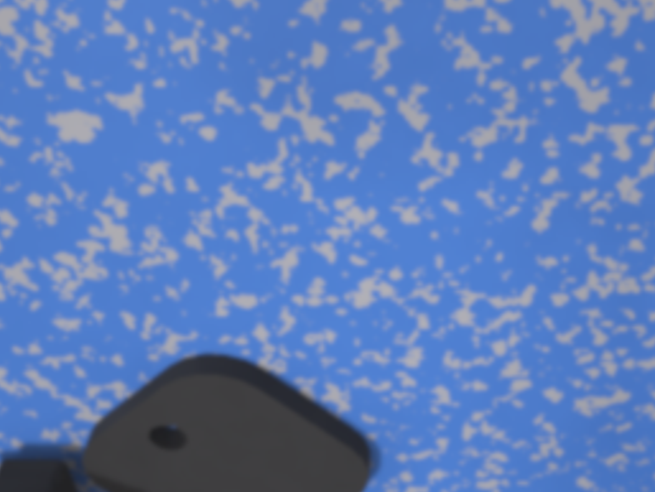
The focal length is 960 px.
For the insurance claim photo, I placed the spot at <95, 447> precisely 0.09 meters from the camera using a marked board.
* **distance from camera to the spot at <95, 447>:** 0.09 meters
